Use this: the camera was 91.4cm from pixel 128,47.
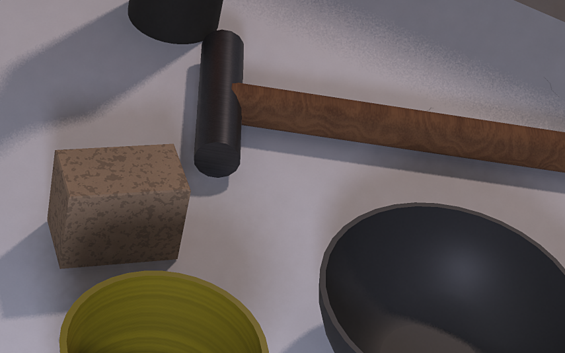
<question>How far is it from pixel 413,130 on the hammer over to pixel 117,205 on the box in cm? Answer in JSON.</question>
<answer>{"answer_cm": 21.5}</answer>
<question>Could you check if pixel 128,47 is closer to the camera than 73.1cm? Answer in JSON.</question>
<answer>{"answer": false}</answer>
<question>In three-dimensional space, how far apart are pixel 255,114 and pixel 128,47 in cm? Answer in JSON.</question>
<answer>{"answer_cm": 10.6}</answer>
